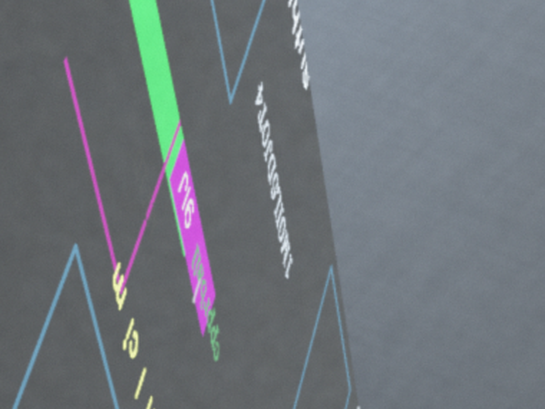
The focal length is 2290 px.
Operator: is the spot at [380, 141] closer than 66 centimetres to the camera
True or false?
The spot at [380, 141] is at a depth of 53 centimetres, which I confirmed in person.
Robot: True.
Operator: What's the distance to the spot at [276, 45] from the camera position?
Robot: Approximately 37.7 centimetres.
